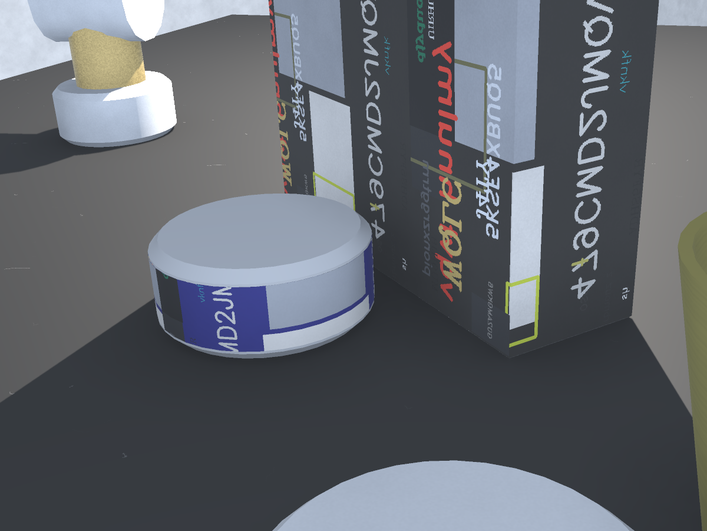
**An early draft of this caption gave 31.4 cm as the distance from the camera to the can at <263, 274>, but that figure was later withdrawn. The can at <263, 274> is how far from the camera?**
30.4 cm

